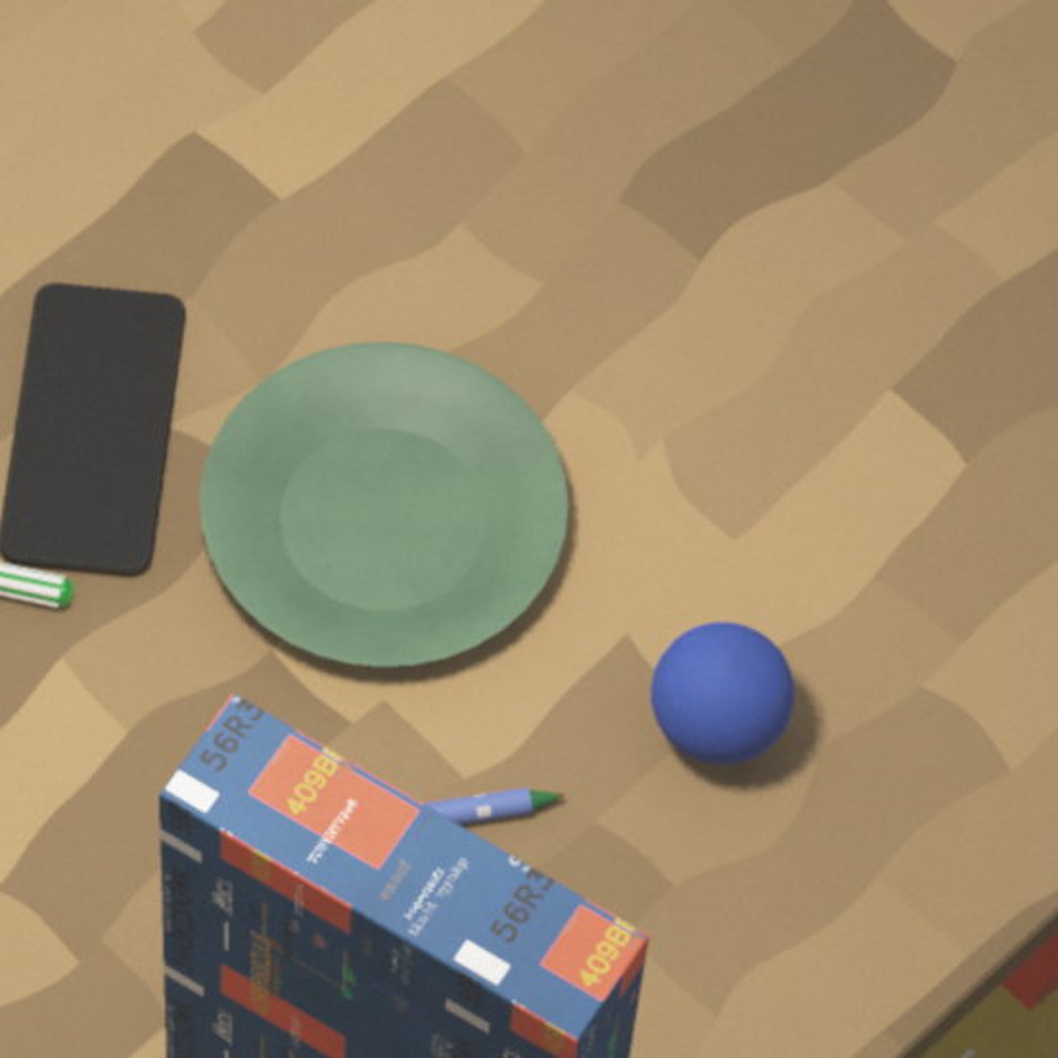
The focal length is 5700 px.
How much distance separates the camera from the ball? 2.47m.
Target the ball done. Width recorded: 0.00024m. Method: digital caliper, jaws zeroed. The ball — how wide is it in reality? It looks closer to 0.06m, so I'd double-check that 0.00024m.
